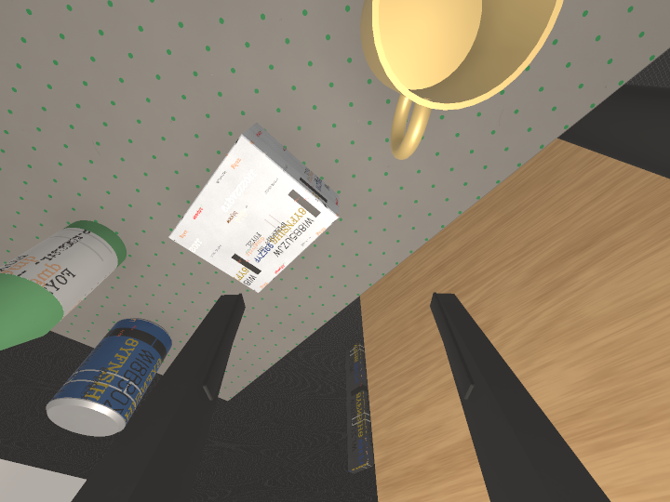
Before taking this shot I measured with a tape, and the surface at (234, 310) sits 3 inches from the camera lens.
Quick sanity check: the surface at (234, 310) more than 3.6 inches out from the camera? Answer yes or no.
no

